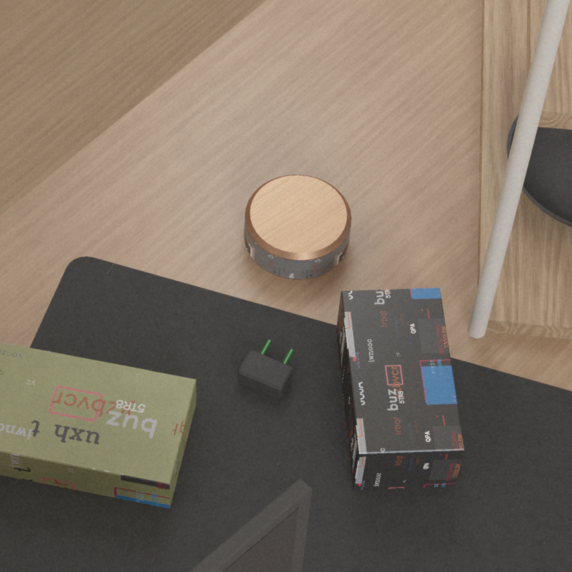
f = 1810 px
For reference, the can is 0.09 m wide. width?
0.09 m
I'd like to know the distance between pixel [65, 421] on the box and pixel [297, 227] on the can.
about 0.27 m
